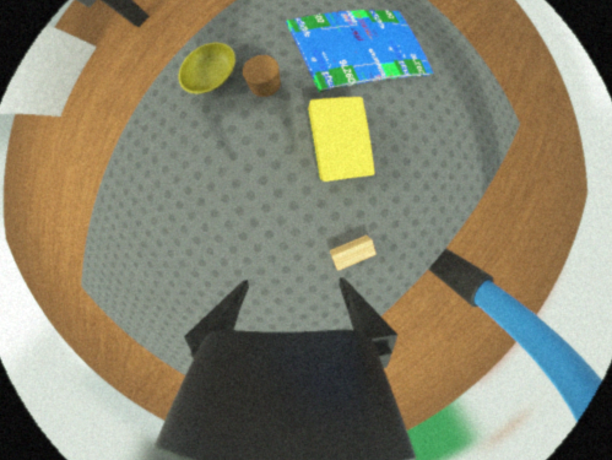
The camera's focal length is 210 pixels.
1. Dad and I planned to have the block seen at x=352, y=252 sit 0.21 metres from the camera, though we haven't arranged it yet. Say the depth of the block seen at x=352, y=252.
0.292 metres
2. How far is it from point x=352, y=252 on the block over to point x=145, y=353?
2.24 metres
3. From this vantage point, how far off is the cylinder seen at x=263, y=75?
0.194 metres
